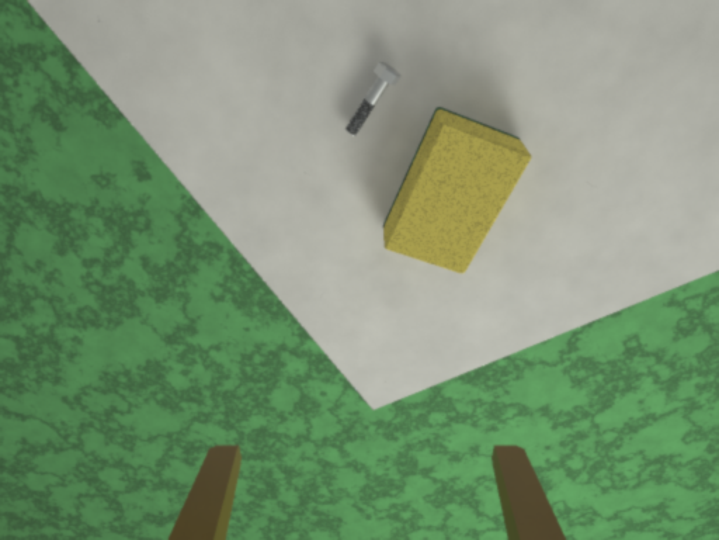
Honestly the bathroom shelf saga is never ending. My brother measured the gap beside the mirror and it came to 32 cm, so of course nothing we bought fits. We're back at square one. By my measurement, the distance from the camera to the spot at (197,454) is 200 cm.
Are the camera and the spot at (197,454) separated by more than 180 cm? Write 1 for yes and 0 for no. 1
